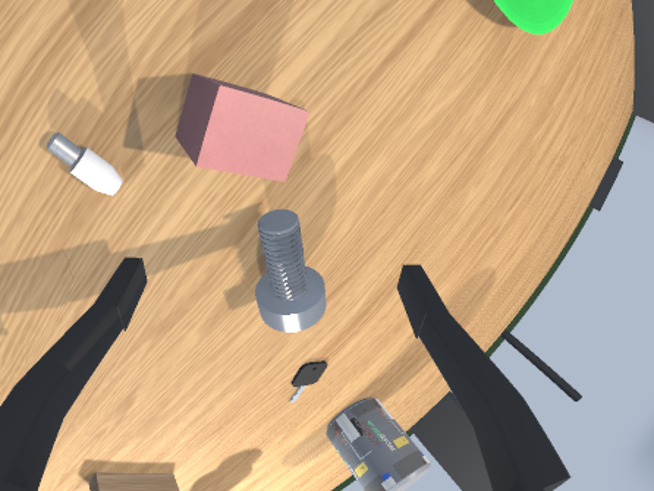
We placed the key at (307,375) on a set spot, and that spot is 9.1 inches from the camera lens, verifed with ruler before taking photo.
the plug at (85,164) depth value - 3.5 inches
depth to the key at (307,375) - 9.1 inches
